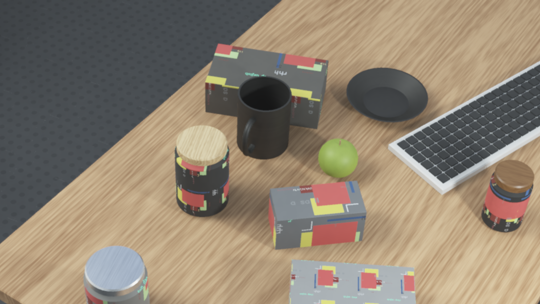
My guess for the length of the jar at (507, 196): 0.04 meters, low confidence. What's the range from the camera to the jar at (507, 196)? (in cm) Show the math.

Real size ≈ 11.7 cm
Edges: (498, 231), (518, 160)
Size in the image = √((518 − 498)² + (231 − 160)²) = 74 px
Focal length ≈ 1050 px
Distance from the camera = focal length × real size ÷ size in the image = 1050 × 11.7 ÷ 74 = 166.0 cm
